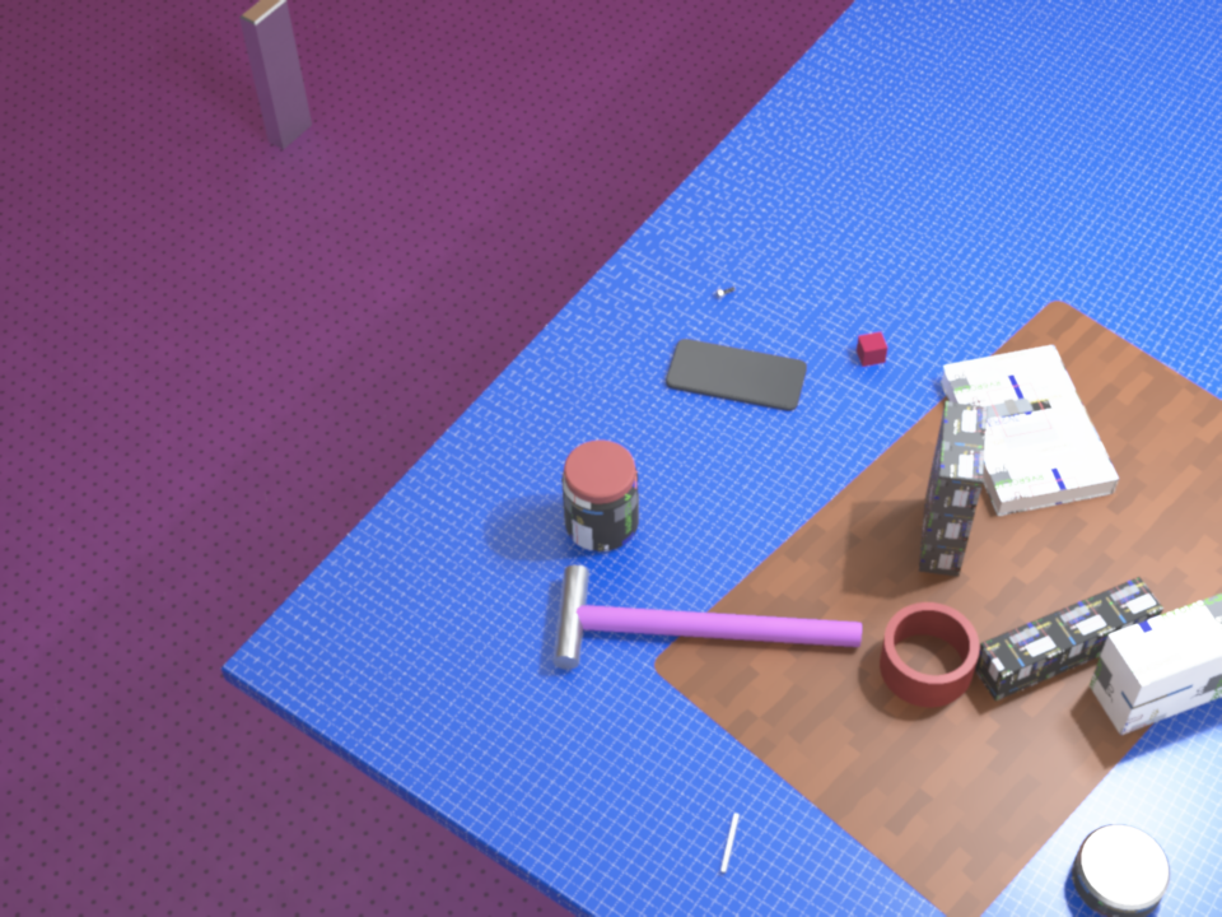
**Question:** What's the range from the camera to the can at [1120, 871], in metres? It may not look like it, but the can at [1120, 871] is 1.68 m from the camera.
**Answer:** 1.68 m

